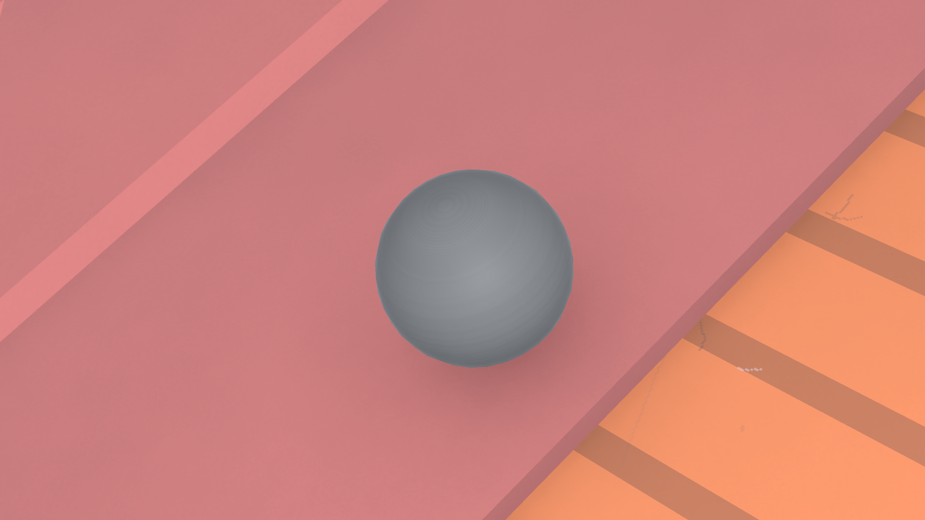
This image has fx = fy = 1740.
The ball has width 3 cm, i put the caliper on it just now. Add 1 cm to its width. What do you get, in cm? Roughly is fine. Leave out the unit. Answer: 4
